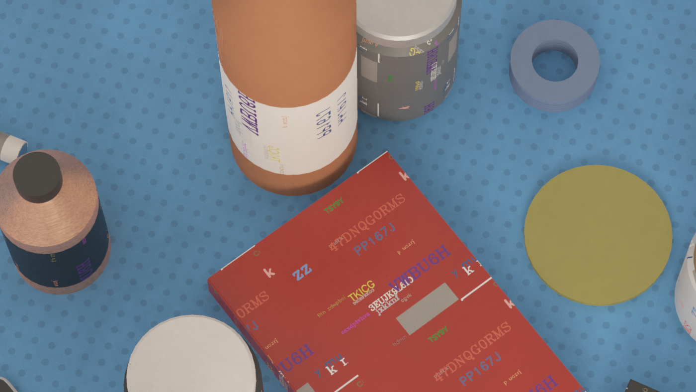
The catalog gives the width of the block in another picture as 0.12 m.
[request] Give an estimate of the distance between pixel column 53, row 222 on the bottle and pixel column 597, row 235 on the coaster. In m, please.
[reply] 0.37 m
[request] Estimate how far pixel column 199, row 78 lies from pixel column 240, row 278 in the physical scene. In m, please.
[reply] 0.16 m
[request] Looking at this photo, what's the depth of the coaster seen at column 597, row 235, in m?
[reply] 1.7 m
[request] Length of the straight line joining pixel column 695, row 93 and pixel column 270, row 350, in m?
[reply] 0.35 m
